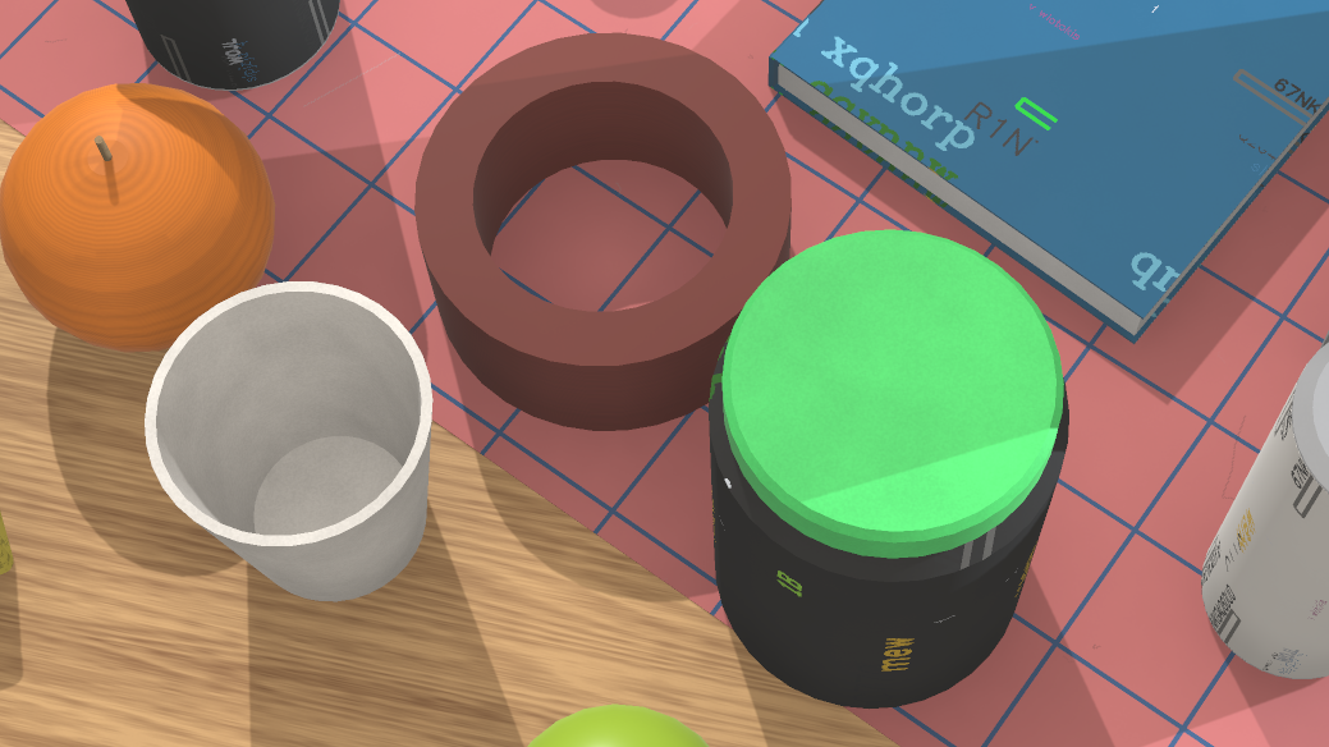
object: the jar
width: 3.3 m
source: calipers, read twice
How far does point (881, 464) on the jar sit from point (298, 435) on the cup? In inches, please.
roughly 8.5 inches
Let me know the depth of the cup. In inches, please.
27.6 inches or so.
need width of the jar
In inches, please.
About 3.3 inches, going by the photo. Is 3.3 m a typo?
